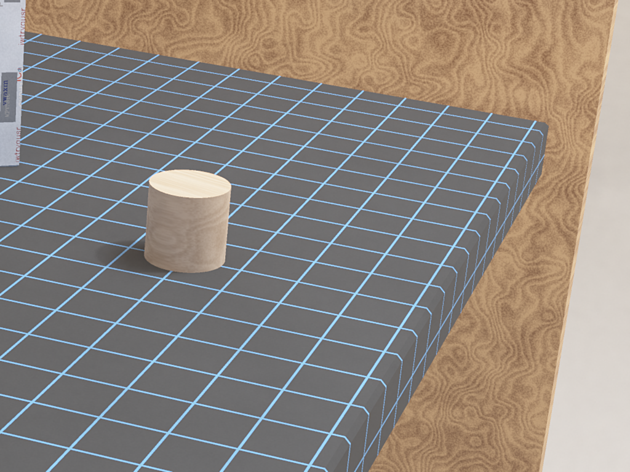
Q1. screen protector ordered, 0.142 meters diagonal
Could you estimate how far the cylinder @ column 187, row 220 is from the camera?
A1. 0.652 meters.

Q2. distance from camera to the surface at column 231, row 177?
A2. 0.764 meters.

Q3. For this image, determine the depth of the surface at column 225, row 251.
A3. 0.671 meters.

